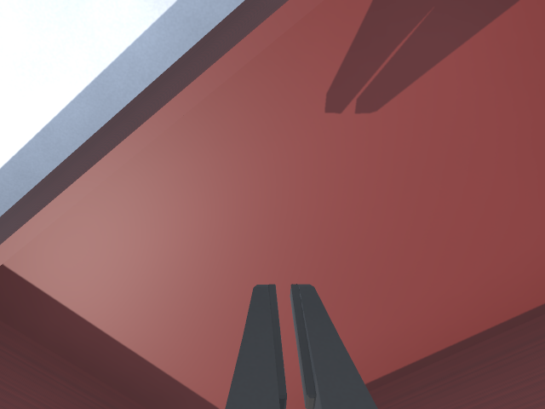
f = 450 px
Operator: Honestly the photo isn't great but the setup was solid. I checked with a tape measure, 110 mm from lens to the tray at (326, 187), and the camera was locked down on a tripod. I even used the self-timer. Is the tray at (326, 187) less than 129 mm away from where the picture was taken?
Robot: Yes
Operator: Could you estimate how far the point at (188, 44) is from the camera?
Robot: That's 91 mm.
